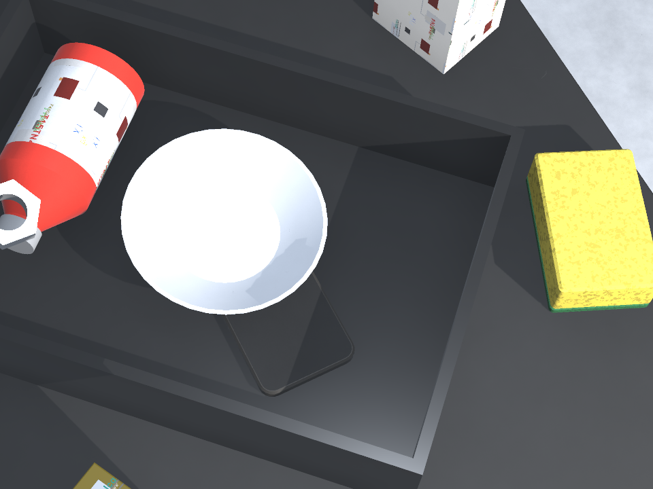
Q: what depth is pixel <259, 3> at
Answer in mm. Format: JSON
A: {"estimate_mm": 947}
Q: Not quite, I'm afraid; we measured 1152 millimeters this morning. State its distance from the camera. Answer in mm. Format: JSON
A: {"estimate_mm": 1152}
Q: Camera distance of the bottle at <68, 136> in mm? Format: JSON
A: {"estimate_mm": 974}
